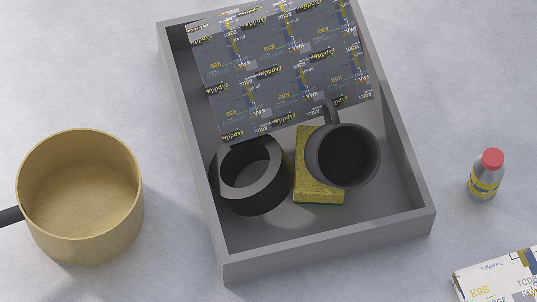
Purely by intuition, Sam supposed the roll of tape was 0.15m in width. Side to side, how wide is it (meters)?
0.11
